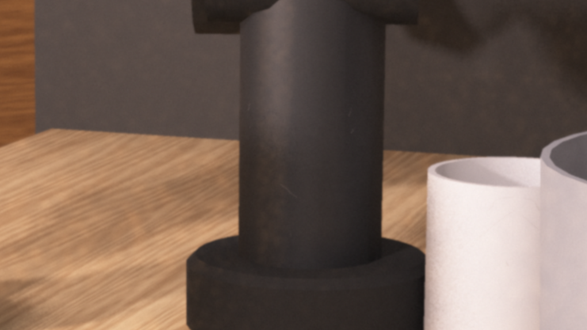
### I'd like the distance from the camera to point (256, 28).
Approximately 1006 mm

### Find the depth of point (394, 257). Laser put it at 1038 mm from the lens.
1038 mm

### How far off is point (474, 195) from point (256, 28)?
Approximately 119 mm

